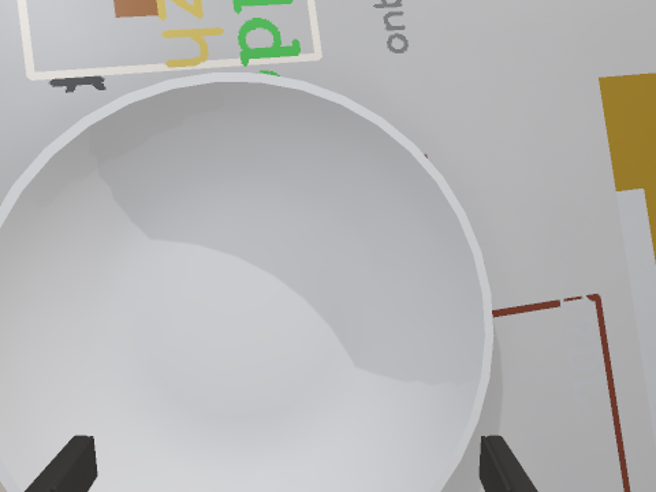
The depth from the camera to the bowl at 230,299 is 201 millimetres.
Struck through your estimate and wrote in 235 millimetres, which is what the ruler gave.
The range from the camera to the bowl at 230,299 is 235 millimetres.
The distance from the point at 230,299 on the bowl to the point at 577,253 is 160 millimetres.
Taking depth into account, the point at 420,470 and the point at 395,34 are 183 millimetres apart.
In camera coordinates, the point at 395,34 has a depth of 261 millimetres.
